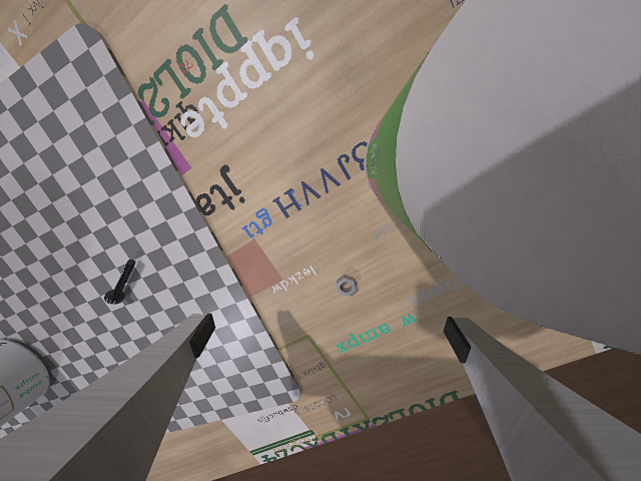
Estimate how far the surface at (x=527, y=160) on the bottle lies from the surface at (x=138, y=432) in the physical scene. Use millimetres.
90
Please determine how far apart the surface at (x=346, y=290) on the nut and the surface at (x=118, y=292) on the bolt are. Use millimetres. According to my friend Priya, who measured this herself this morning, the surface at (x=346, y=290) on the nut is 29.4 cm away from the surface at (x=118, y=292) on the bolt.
294
